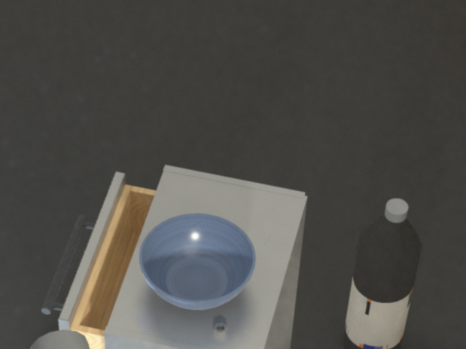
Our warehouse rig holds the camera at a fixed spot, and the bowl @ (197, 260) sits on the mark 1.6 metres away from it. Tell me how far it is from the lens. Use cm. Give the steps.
Distance ≈ 160.0 cm, as given
Answer: 160.0 cm
